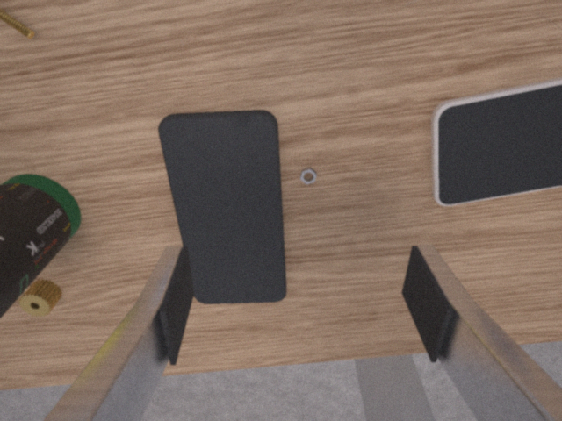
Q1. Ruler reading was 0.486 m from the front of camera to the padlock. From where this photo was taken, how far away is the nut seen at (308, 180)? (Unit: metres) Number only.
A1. 0.251

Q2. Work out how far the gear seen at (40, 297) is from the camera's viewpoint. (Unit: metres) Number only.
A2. 0.285

